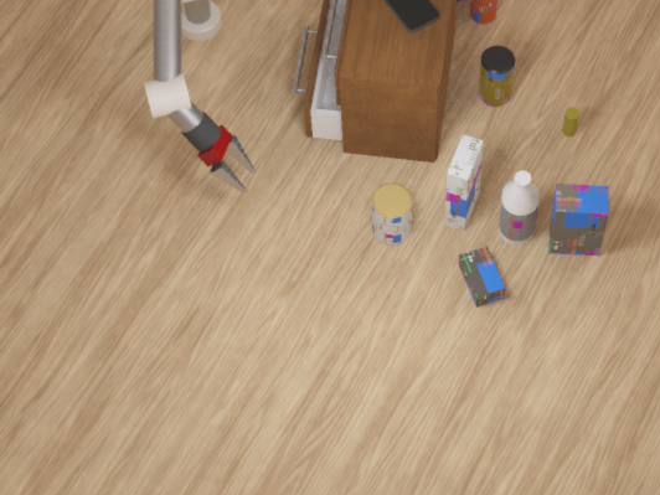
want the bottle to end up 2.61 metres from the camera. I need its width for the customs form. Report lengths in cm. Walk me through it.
Distance ≈ 317.4 cm
Endpoints: (502, 206), (536, 210)
Span in the image = sqrt((536 - 502)^2 + (210 - 206)^2) = 34 px
Focal length ≈ 1750 px
Actual span = distance * span in the image / focal length = 317.4 * 34 / 1750 = 6.2 cm
